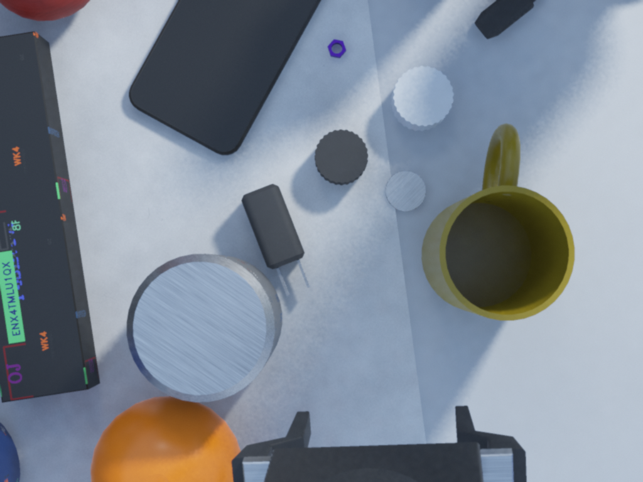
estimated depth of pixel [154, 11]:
71.4 cm
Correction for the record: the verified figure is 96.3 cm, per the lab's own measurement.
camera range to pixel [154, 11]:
96.3 cm
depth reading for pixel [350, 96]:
96.1 cm
